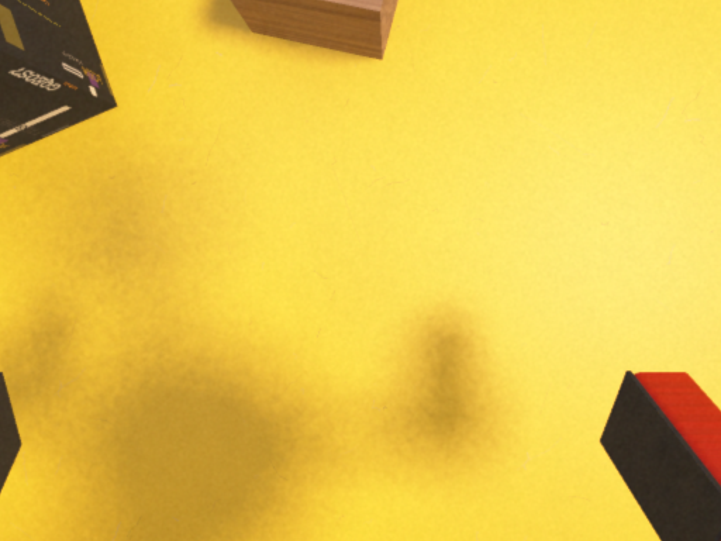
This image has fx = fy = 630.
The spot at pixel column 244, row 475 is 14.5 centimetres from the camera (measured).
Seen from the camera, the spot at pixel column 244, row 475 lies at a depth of 14.5 centimetres.
